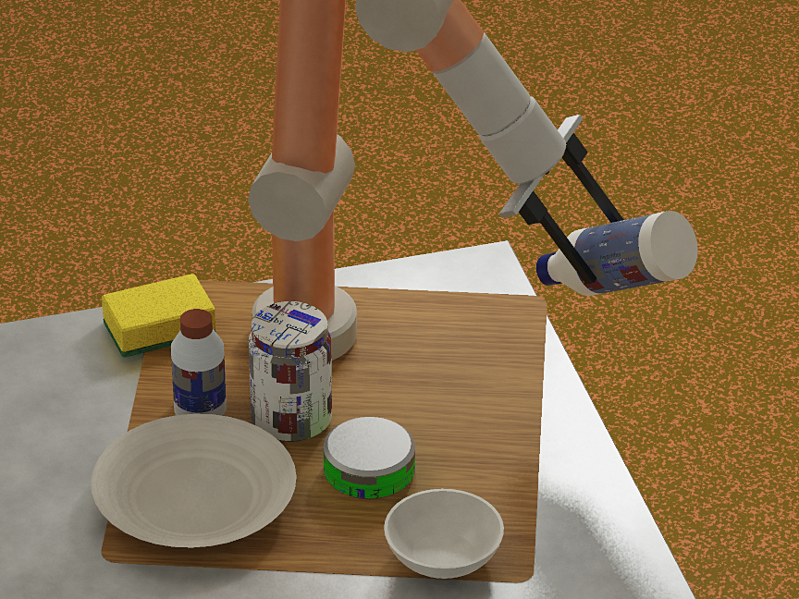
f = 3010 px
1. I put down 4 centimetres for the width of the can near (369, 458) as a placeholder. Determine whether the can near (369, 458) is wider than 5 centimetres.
Yes.
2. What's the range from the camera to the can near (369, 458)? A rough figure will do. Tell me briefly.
I'd estimate 277 centimetres.
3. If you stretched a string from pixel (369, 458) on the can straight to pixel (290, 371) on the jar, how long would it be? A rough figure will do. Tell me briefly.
About 11 centimetres.
